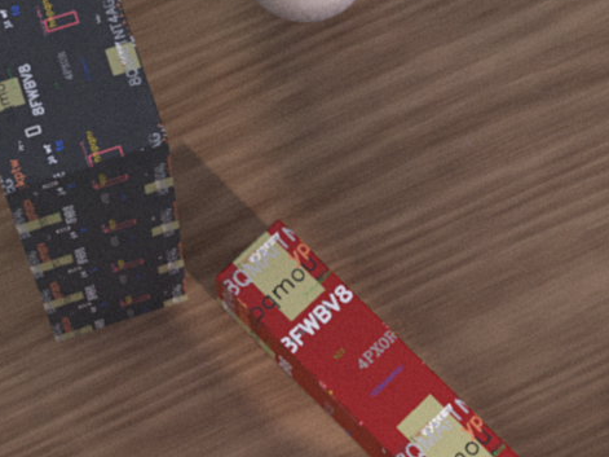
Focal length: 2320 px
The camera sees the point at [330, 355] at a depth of 100.2 cm.
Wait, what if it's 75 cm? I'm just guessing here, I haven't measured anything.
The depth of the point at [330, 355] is 100.2 cm.
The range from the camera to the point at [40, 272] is 93.9 cm.
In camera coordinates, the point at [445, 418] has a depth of 99.4 cm.
